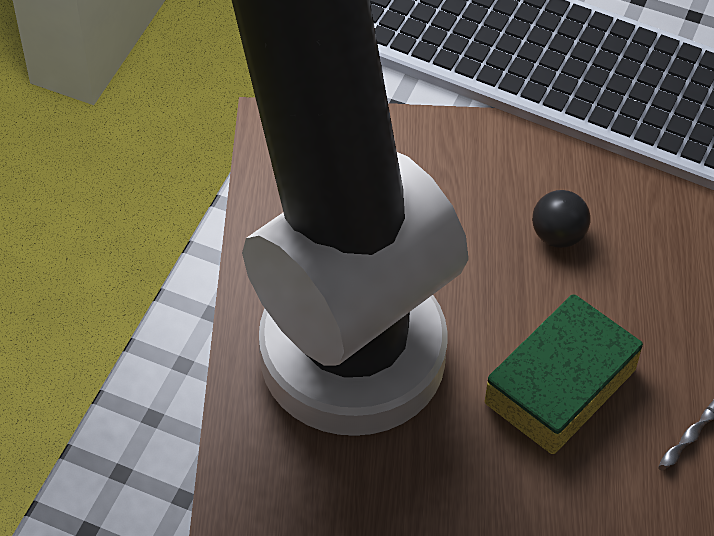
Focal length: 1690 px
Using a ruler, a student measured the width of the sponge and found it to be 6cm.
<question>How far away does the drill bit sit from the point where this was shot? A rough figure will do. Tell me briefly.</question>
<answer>Depth: 103cm.</answer>
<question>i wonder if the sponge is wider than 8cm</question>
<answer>no</answer>
